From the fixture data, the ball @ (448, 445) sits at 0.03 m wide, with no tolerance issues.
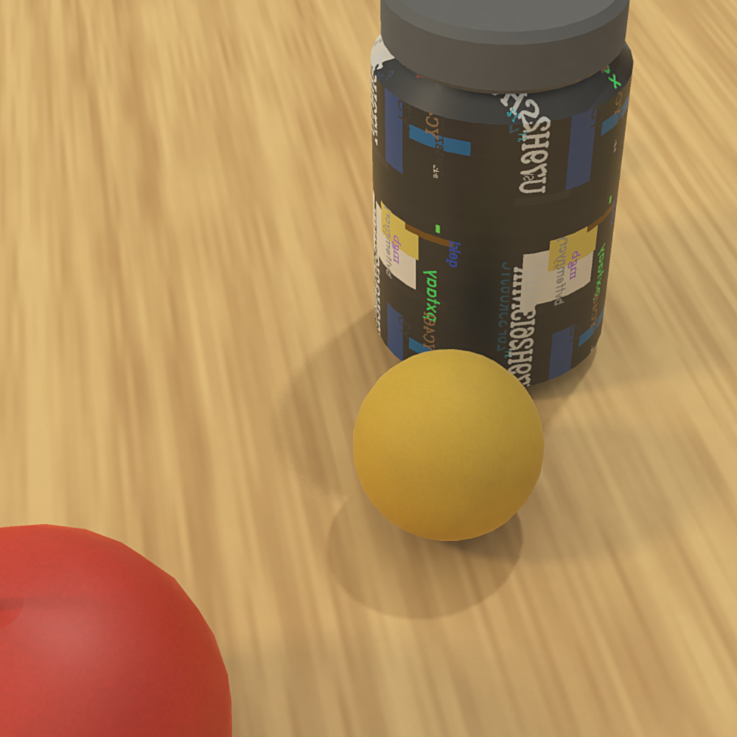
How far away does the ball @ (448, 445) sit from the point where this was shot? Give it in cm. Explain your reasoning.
Physical span ≈ 3.0 cm (from the question)
Endpoints: (353, 445), (544, 445)
Span in pixels = 544 − 353 = 191 px
Focal length ≈ 1390 px
Depth = focal length × physical span / span in pixels = 1390 × 3.0 / 191 = 21.8 cm
